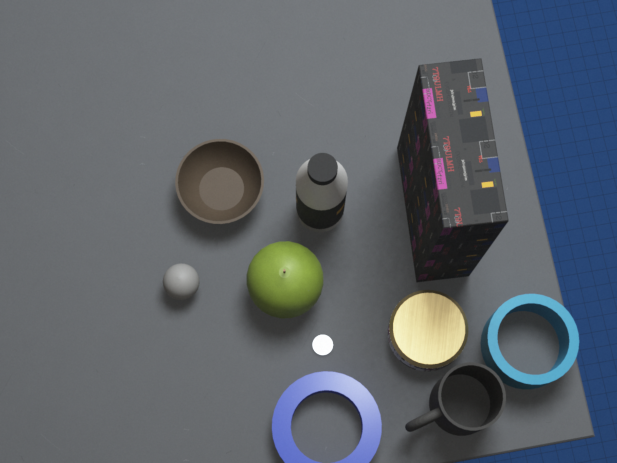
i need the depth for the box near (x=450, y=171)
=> Around 100.8 cm.
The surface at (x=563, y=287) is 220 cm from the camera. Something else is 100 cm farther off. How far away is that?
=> 320 cm.
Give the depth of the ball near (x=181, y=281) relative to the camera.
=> Around 119.5 cm.
